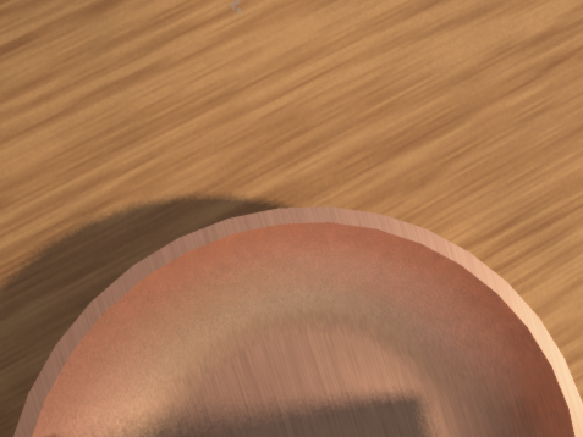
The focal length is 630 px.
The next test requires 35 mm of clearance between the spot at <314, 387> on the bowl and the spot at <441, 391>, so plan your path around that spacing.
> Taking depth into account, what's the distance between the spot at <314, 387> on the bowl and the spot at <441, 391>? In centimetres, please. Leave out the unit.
2.7
